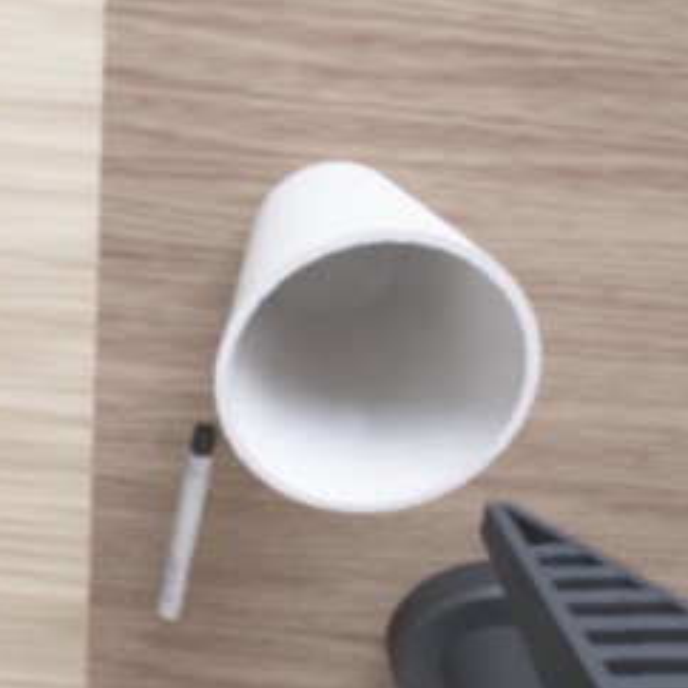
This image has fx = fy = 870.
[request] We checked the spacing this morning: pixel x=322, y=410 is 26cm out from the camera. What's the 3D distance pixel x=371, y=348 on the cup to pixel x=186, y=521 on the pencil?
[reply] approximately 10.7cm
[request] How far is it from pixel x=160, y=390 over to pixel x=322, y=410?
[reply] approximately 8.3cm
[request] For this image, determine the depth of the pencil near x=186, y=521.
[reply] approximately 33.3cm
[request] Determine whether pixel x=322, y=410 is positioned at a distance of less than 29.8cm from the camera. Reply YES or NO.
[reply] YES
